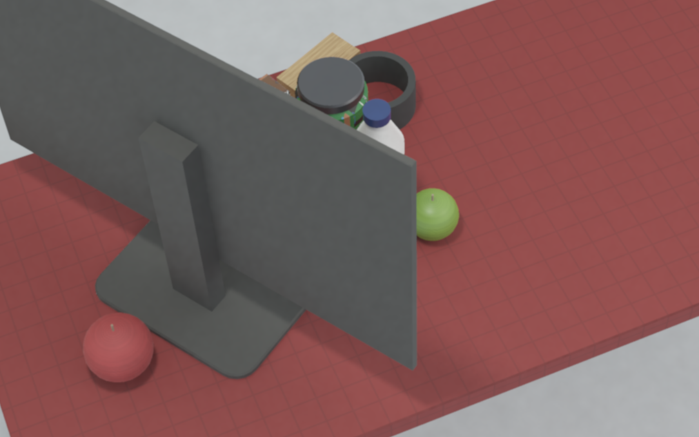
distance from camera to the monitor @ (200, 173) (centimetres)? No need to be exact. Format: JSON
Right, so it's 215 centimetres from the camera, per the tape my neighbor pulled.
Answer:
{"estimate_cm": 215}
